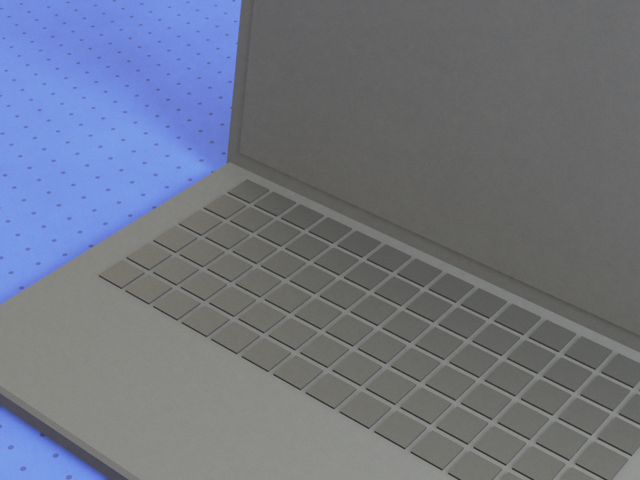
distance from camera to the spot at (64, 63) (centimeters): 82.4
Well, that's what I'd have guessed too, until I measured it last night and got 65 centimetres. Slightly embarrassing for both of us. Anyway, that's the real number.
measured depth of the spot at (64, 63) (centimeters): 65
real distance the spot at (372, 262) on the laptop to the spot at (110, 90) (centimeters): 19.9
